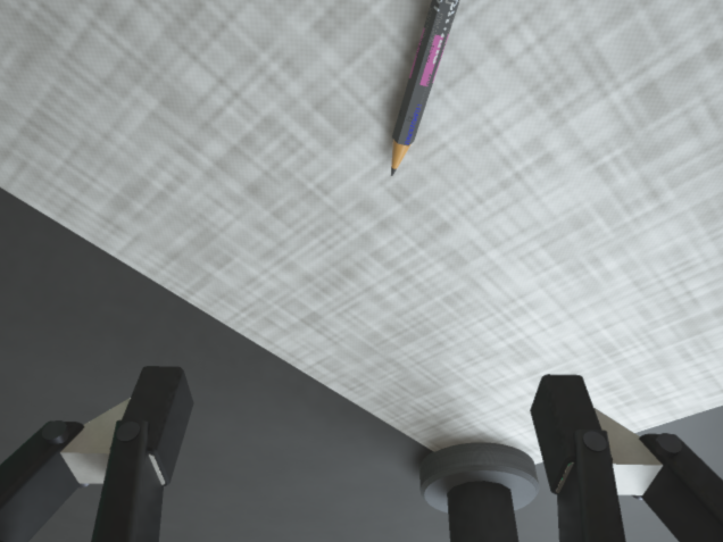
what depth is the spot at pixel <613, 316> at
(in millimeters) 300
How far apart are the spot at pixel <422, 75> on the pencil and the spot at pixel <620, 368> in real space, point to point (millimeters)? 231
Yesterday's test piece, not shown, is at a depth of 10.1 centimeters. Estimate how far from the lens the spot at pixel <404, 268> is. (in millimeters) 280
